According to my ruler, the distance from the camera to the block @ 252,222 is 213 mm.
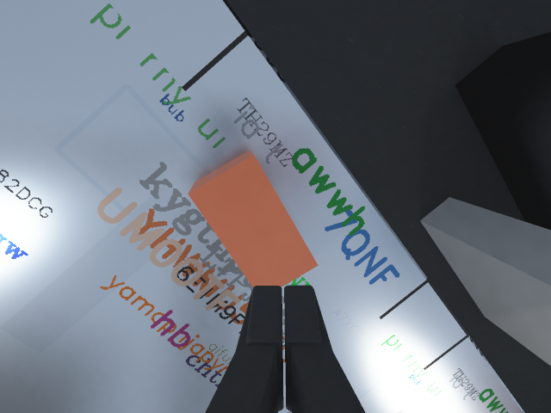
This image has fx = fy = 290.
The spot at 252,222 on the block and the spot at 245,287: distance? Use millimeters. 90 mm
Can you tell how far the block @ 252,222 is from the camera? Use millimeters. No need to estimate: it's 213 mm.
